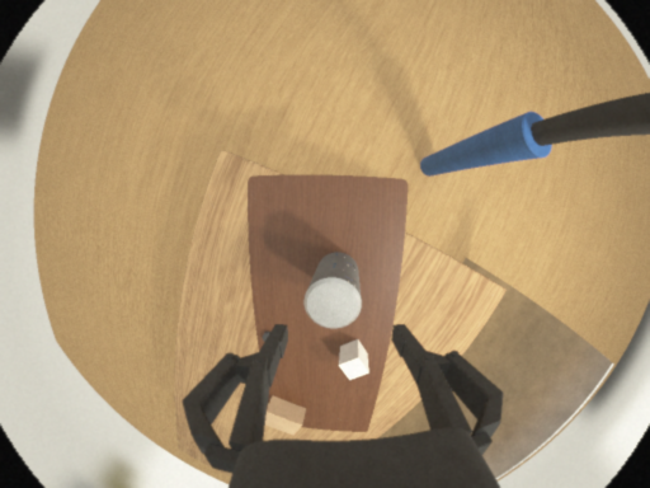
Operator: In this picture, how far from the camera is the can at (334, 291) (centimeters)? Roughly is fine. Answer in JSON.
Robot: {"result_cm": 25}
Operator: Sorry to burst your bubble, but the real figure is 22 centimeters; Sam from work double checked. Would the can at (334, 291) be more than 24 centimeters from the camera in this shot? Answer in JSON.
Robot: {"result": false}
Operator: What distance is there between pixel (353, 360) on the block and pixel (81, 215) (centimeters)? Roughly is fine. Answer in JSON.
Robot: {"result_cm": 214}
